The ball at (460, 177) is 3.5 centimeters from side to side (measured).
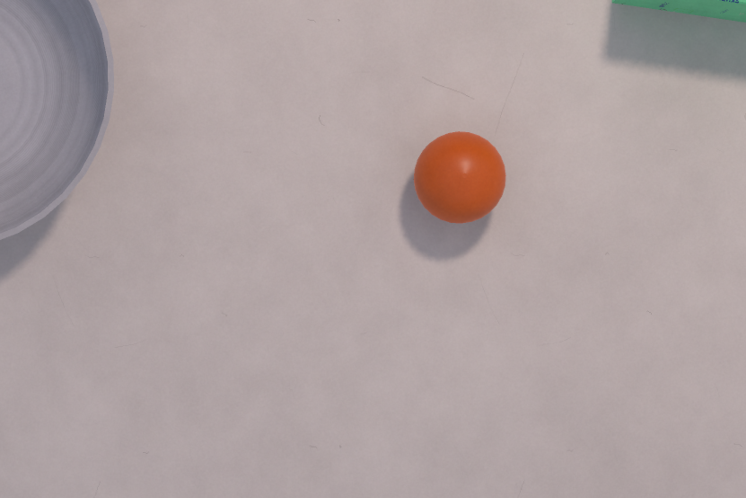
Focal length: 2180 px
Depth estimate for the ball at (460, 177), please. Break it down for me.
True size ≈ 3.5 cm (your figure)
Opposite edges: (427, 209), (491, 145)
Apparent size = √((491 - 427)² + (209 - 145)²) = 91 px
Distance = focal length · true size / apparent size = 2180 · 3.5 / 91 = 83.8 cm
